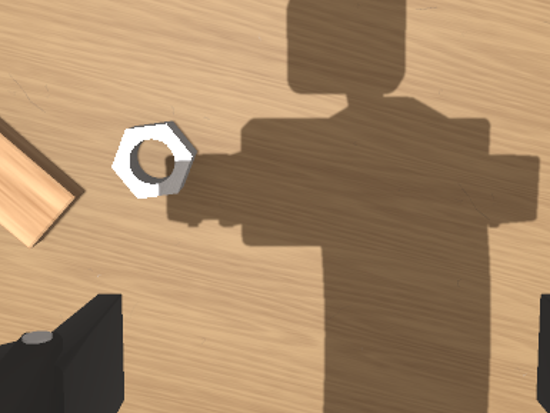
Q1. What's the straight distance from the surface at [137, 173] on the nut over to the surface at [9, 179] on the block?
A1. About 6 centimeters.

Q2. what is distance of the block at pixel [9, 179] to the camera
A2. About 30 centimeters.

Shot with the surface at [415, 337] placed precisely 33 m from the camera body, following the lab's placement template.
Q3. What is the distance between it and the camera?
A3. 33 m can't be right. It looks like about 33 centimeters.

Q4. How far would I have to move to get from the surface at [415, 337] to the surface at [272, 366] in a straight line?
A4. About 7 centimeters.

